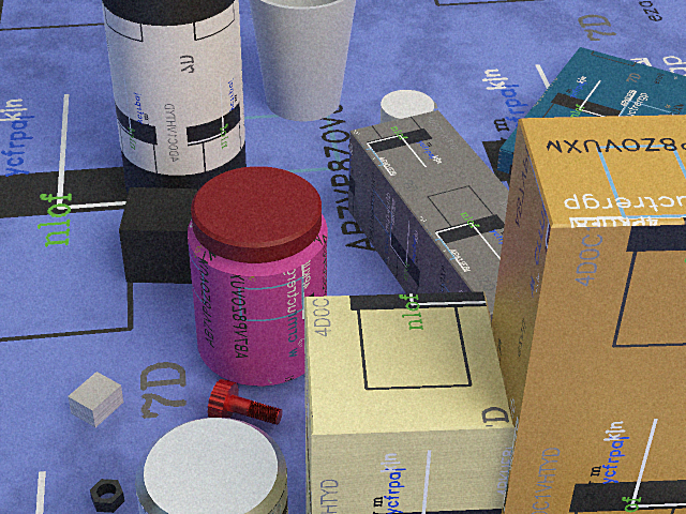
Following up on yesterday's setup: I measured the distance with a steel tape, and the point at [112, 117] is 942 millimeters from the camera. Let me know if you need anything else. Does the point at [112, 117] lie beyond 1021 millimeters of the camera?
no
